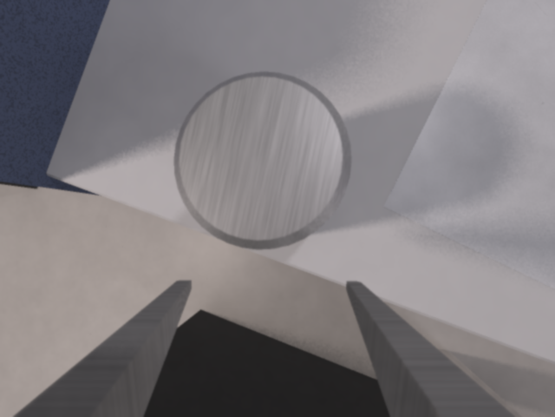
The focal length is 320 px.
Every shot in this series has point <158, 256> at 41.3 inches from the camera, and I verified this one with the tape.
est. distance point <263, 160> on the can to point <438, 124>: 6.4 inches
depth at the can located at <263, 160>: 5.1 inches
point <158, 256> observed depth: 41.3 inches
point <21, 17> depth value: 7.9 inches
